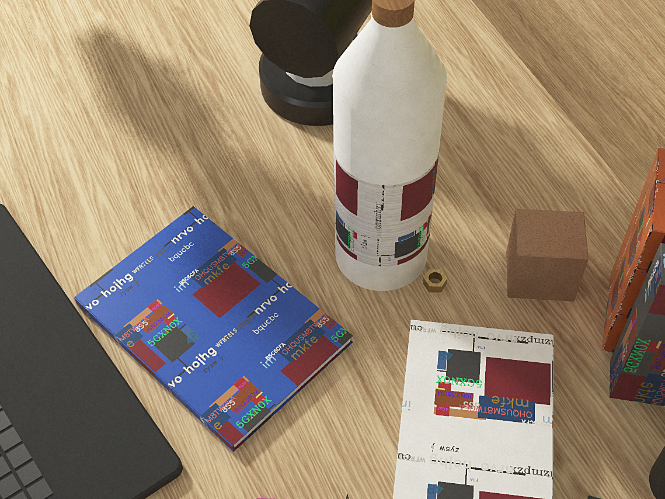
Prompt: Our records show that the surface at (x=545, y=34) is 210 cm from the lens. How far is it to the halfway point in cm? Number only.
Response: 105

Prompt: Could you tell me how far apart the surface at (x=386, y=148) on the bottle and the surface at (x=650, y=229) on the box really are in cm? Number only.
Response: 20.5

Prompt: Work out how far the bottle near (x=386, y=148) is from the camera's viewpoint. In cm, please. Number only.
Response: 76.4

